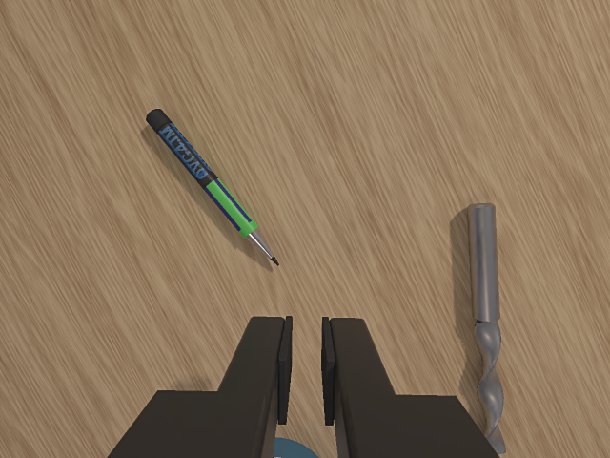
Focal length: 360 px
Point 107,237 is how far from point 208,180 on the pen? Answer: 6.7cm.
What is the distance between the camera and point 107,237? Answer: 19.5cm.
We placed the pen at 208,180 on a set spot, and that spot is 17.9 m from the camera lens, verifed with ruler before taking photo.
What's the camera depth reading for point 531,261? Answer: 18.4cm.
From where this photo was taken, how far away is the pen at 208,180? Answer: That 17.9 m doesn't fit this picture. I'd estimate 17.9cm.
